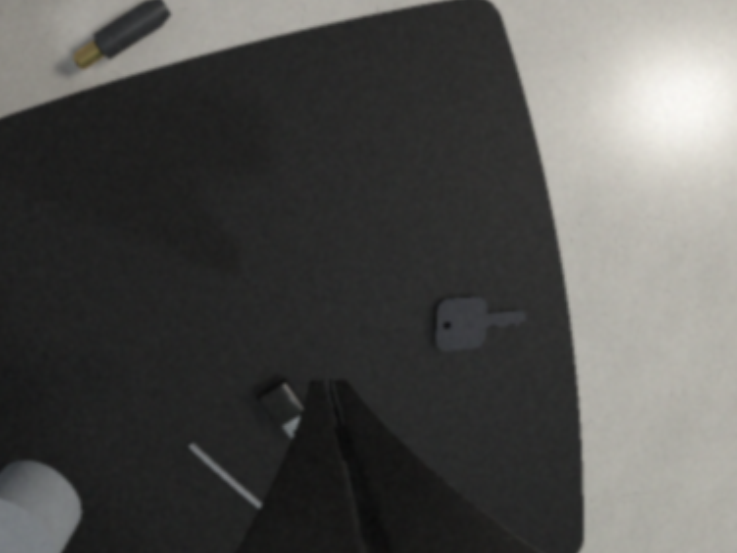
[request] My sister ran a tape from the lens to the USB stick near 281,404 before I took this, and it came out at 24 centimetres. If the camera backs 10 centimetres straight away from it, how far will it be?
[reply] 34 centimetres
